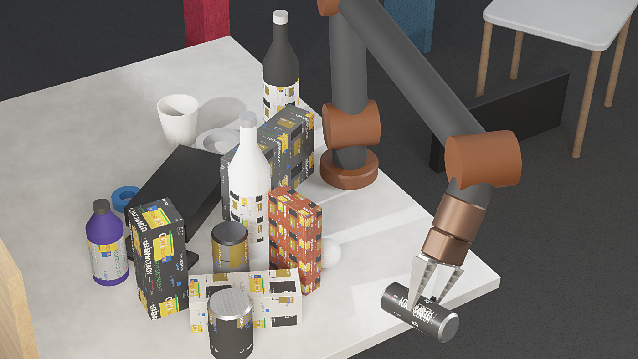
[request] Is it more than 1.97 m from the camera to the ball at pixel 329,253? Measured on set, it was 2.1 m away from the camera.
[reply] yes
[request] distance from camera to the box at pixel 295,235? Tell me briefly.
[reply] The range from the camera to the box at pixel 295,235 is 2 m.
